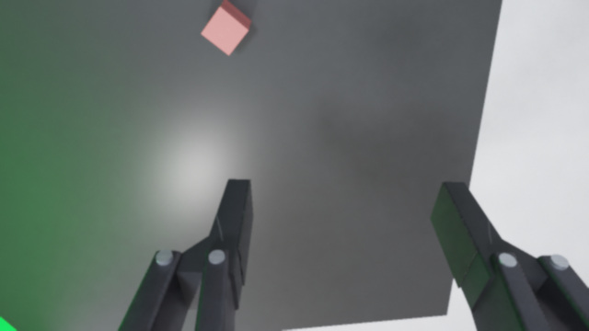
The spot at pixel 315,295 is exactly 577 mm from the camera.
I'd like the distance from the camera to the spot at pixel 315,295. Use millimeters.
It's 577 mm away.
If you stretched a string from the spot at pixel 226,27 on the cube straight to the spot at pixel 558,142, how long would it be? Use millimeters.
It comes to 1231 mm.
